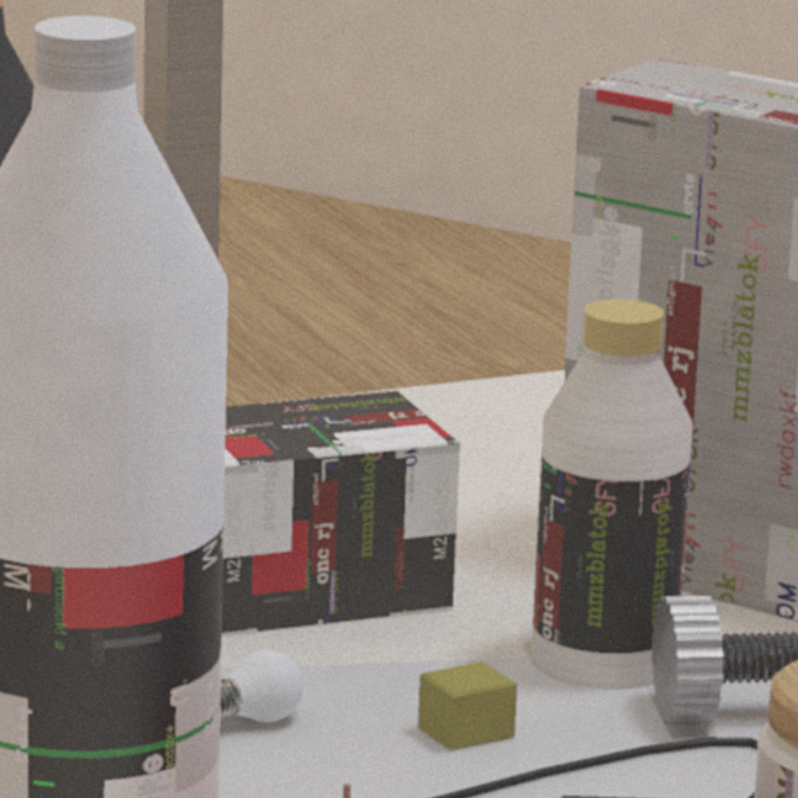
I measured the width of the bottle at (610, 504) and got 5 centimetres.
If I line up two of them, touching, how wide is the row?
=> 10 centimetres
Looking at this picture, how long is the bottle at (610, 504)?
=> ~14 centimetres
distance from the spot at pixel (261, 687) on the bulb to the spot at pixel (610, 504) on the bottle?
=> ~14 centimetres
